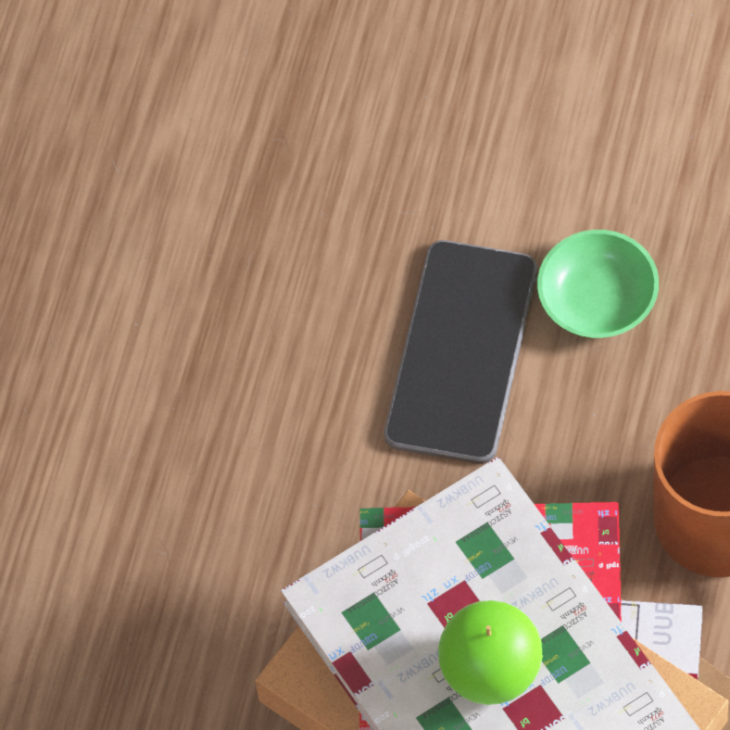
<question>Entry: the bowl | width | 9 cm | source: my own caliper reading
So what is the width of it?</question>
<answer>9 cm</answer>
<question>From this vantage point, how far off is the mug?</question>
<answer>324 cm</answer>
